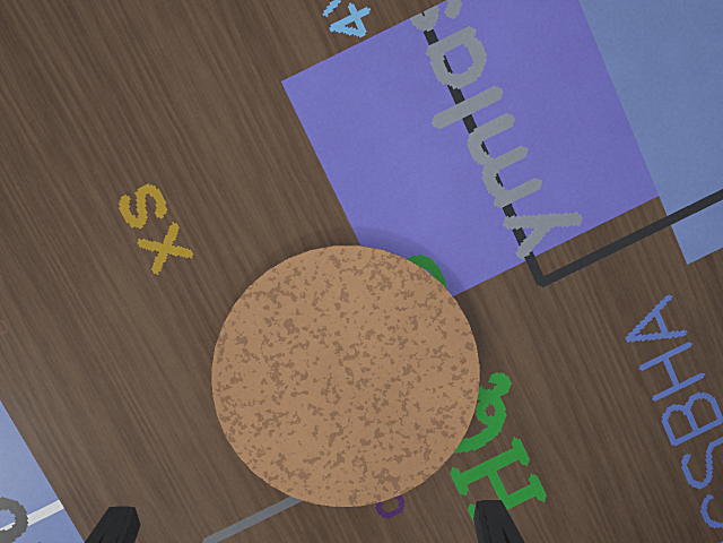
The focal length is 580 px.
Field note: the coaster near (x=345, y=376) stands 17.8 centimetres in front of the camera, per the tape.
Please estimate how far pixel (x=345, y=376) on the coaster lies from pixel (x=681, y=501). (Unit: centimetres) Approx. 12 centimetres
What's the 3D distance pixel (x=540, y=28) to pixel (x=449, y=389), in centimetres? Approx. 11.1 centimetres
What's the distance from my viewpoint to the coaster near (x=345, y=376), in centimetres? 17.8 centimetres
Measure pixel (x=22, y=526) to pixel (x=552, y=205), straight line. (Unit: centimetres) Approx. 19.2 centimetres
